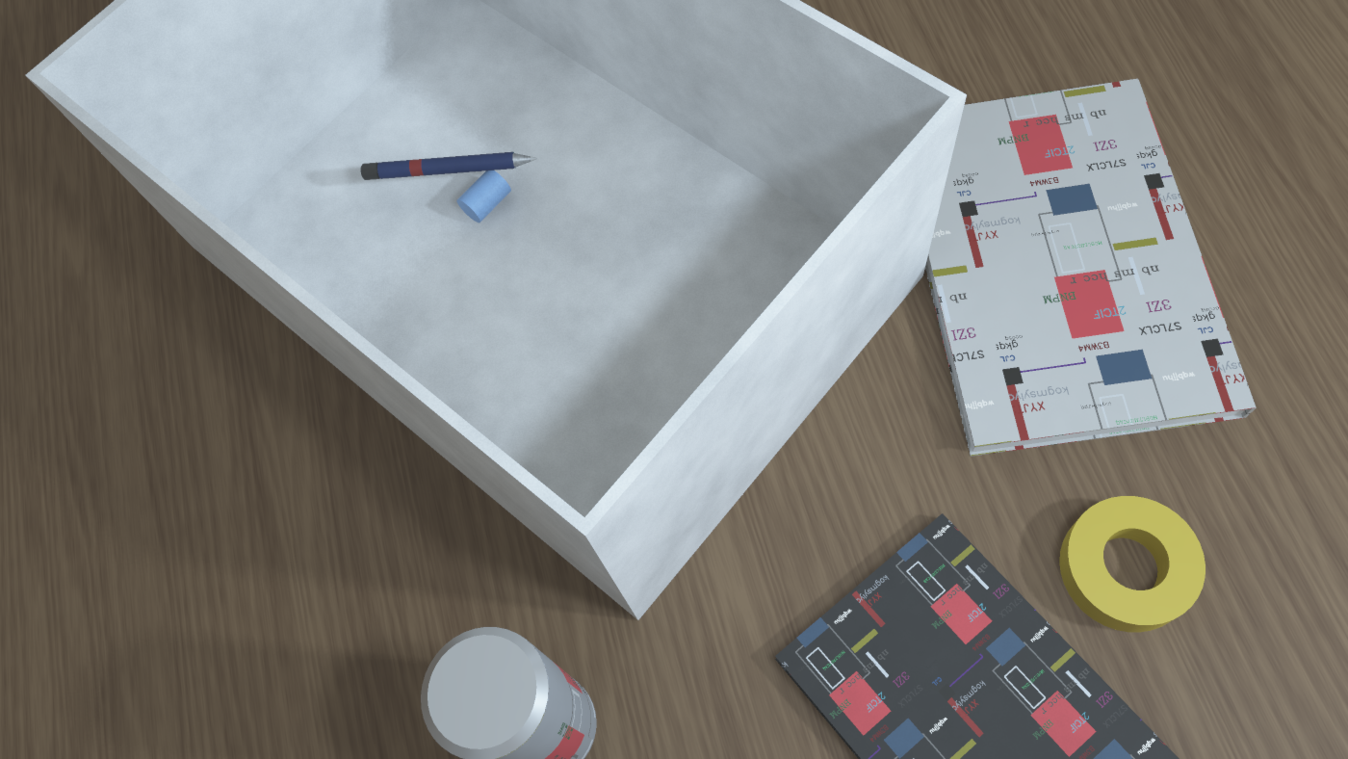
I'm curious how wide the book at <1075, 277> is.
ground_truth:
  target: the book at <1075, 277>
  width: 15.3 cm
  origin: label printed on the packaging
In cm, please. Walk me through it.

Real size: about 15.3 cm (as stated)
No estimate is needed, so the answer is 15.3 cm.
